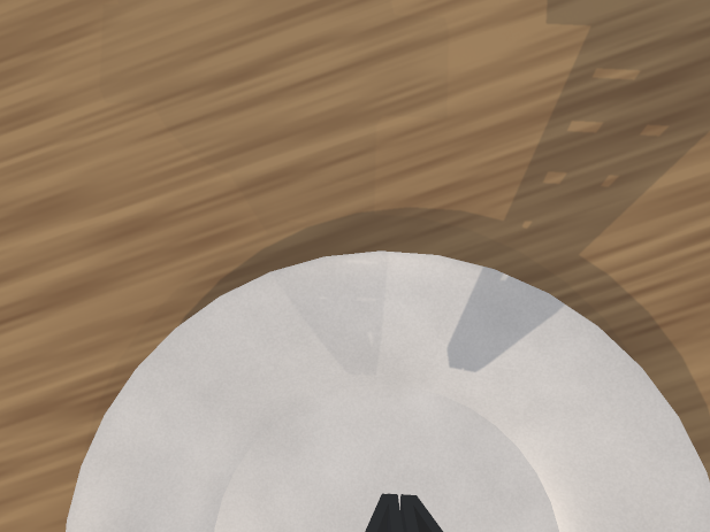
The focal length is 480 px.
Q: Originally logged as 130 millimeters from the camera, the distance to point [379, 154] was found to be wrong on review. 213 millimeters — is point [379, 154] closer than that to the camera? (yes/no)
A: yes
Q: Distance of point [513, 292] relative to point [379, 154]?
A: 59 millimeters
